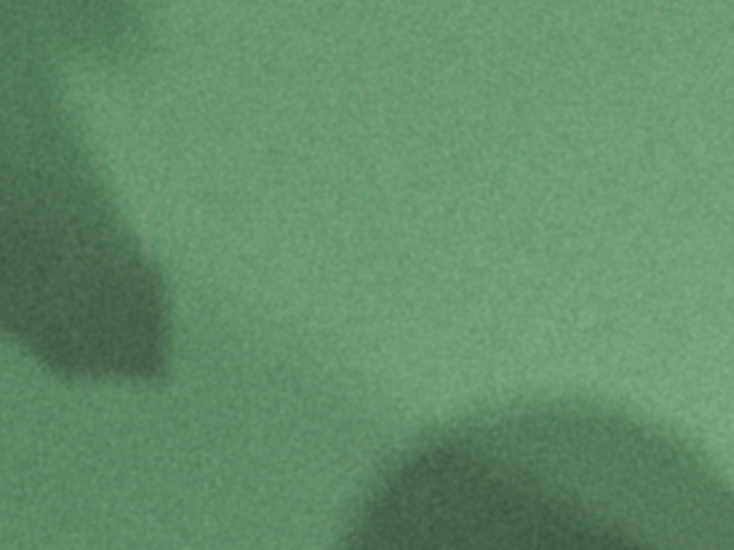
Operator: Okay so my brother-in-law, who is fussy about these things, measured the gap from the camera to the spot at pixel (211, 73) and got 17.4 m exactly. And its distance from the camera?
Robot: It looks closer to 17.4 cm, so I'd double-check that 17.4 m.
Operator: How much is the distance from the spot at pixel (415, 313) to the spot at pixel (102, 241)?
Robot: ~5.1 cm.
